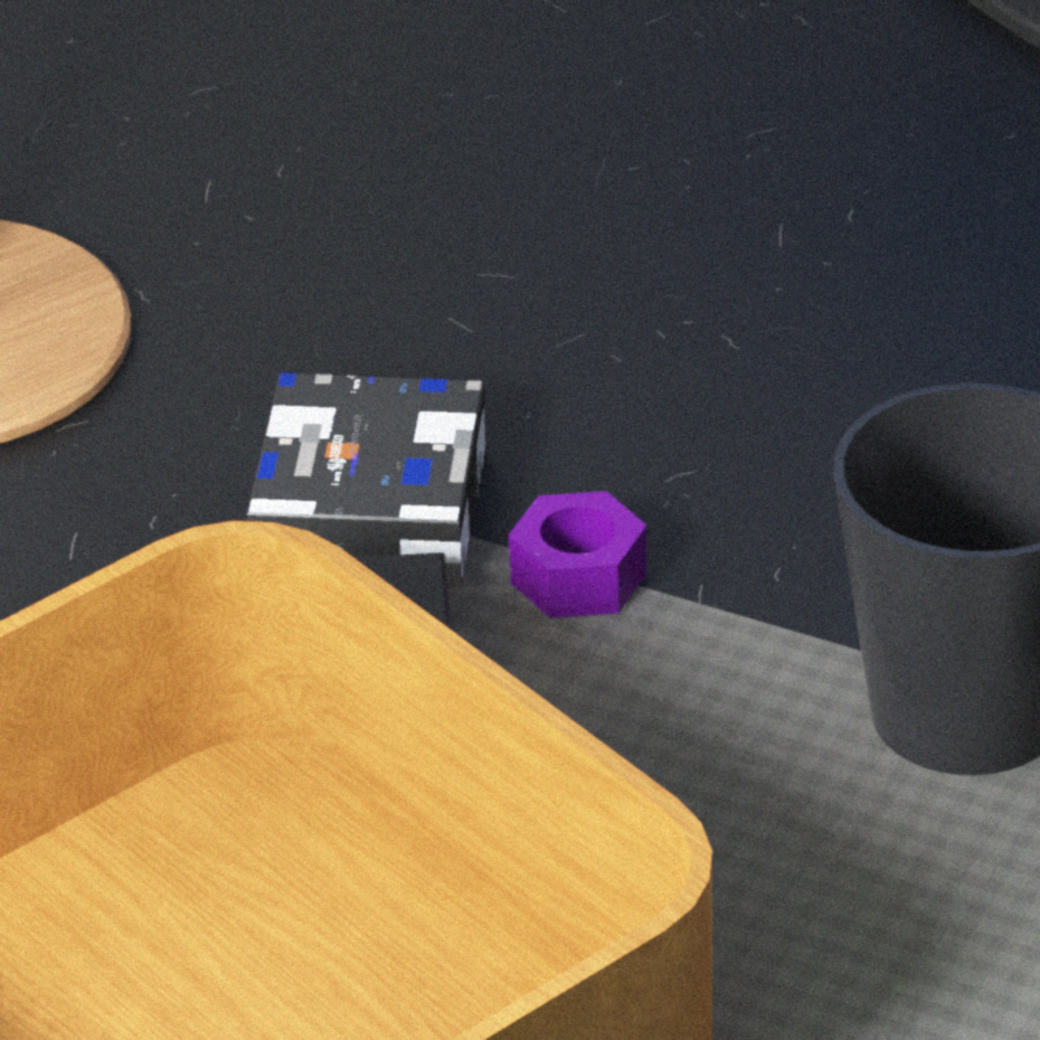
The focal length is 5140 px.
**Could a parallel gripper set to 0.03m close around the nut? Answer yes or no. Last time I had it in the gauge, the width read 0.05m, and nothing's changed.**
no

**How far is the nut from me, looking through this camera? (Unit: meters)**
around 1.9m

